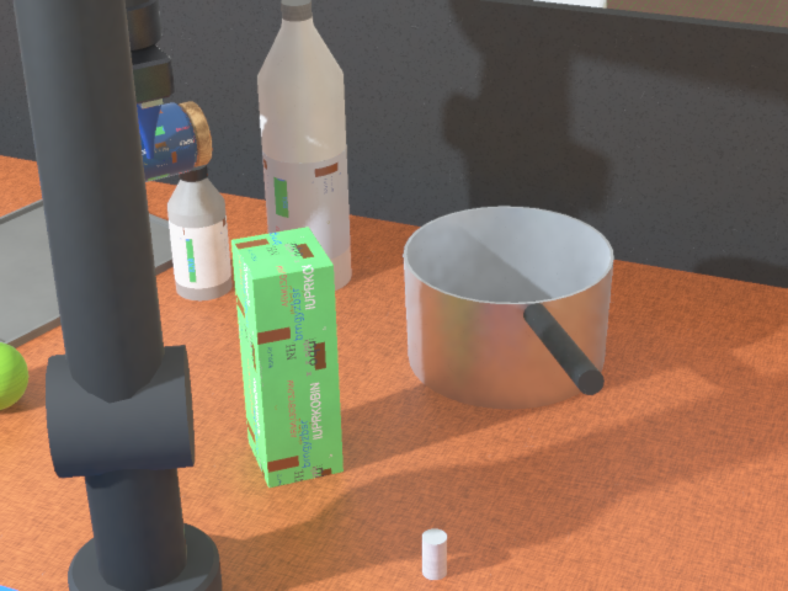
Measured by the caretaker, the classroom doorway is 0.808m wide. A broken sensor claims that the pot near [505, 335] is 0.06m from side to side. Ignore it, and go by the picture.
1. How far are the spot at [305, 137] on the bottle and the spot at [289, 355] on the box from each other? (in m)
0.335m
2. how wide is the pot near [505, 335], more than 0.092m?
yes
